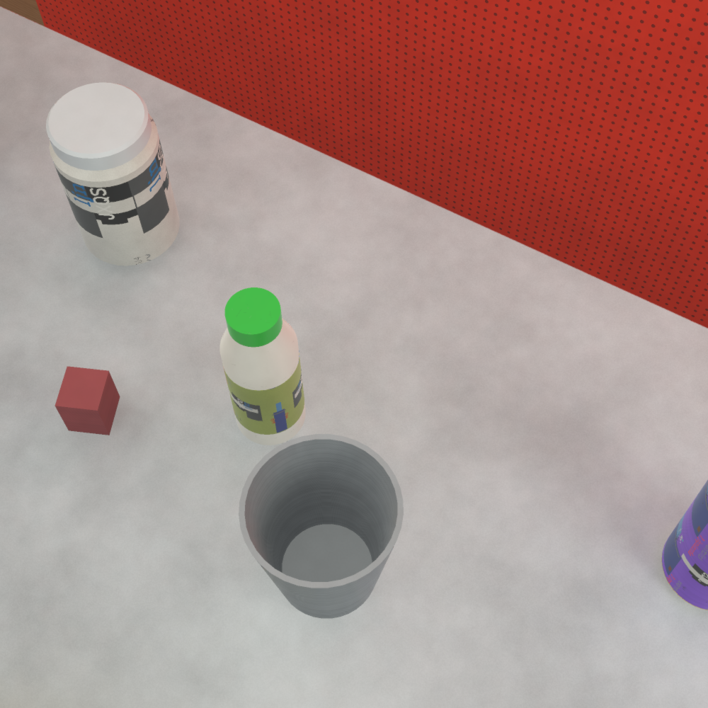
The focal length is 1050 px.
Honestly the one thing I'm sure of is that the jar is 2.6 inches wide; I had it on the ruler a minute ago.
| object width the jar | 2.6 inches |
